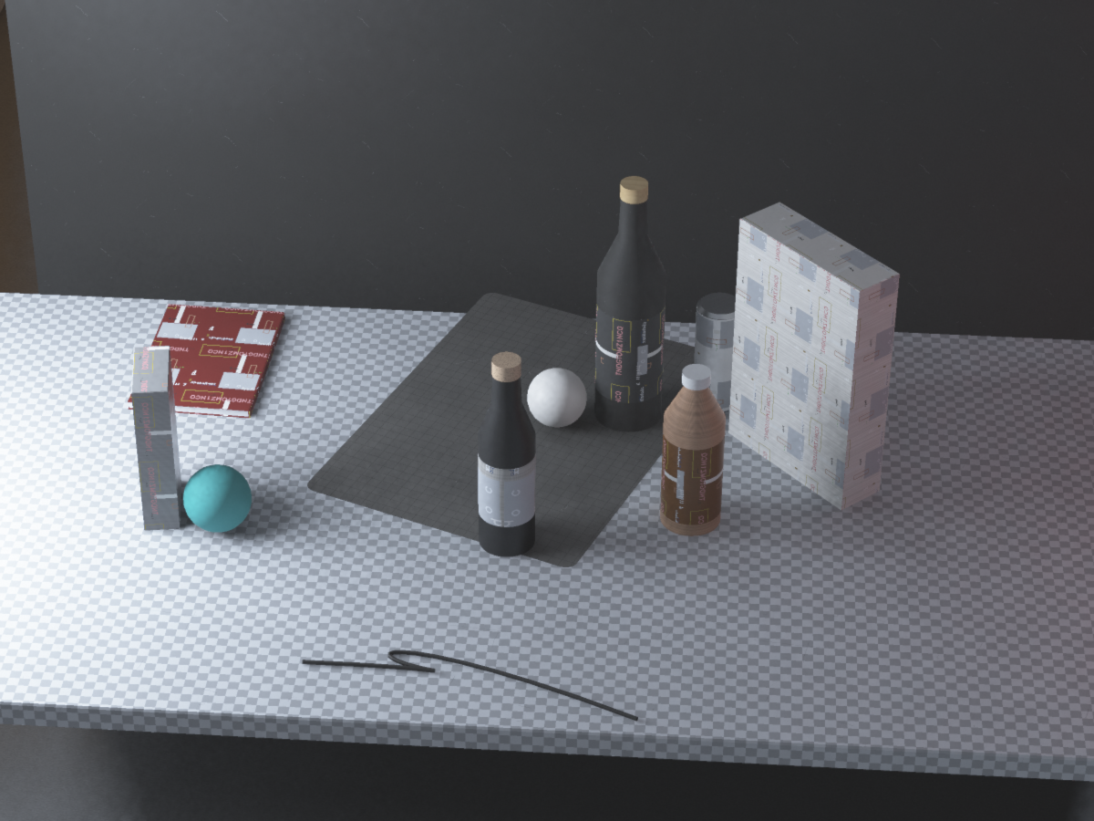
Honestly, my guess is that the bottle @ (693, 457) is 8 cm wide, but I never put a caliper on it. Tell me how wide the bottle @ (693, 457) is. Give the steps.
Depth: about 295.9 cm
Edge pixels: (663, 448), (723, 451)
Apparent span = sqrt((723 - 663)^2 + (451 - 448)^2) = 60 px
Focal length: about 2810 px
Real span = depth * apparent span / focal length = 295.9 * 60 / 2810 = 6.3 cm
